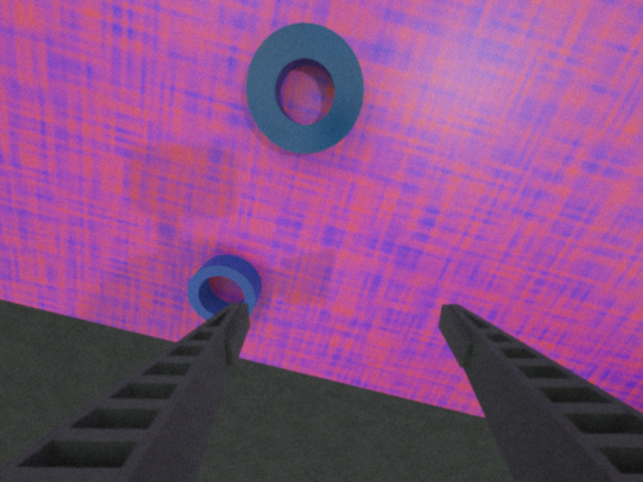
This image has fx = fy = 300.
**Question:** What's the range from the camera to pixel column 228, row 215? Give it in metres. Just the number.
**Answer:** 0.207

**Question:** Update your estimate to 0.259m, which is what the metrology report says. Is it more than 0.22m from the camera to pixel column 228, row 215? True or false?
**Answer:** True

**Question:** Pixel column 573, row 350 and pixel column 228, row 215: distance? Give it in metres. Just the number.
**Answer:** 0.345

